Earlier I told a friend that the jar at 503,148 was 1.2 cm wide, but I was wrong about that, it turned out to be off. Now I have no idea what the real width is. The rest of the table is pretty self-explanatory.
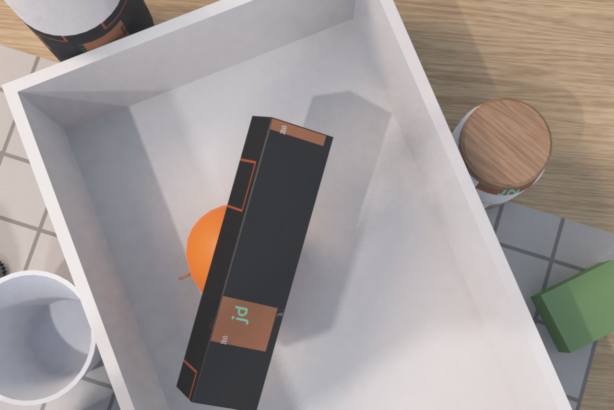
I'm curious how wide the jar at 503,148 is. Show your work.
Depth ≈ 60.2 cm
Opposite edges: (466, 165), (549, 129)
Size in the image = √((549 - 466)² + (165 - 129)²) = 90 px
Focal length ≈ 890 px
True size = depth × size in the image / focal length = 60.2 × 90 / 890 = 6.1 cm
